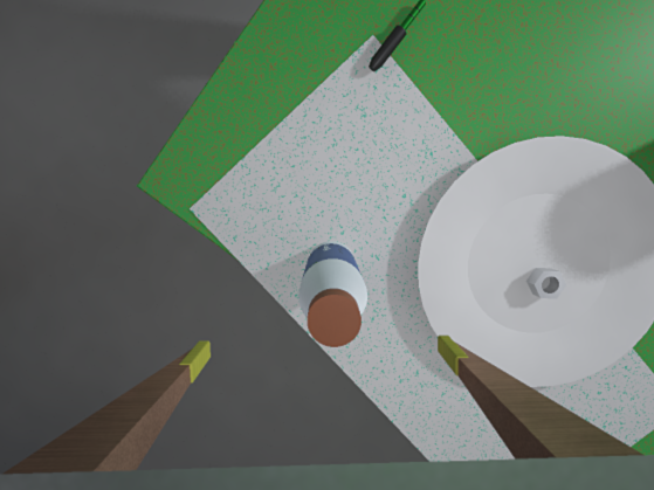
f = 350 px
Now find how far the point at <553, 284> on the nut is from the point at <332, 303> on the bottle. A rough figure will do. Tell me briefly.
Around 10 inches.
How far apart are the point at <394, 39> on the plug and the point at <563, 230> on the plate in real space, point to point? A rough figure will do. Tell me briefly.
They're about 9 inches apart.
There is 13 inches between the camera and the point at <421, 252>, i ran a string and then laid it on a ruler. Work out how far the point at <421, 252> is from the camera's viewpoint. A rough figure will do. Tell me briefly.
It's 13 inches, as stated.
